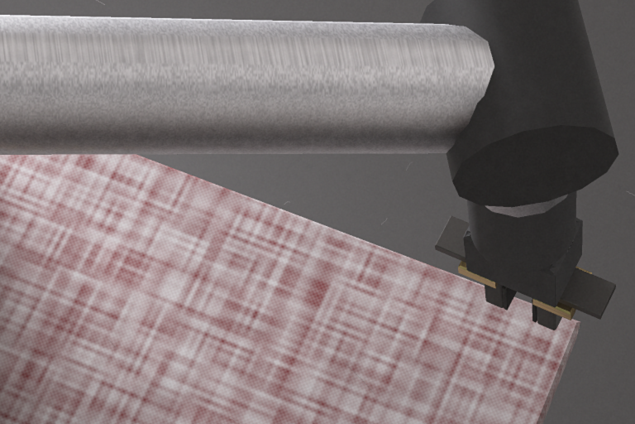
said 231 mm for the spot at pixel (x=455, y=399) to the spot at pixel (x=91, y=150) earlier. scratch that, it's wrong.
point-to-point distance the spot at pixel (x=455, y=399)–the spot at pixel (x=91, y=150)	407 mm.
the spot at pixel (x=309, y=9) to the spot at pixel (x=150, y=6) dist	169 mm.
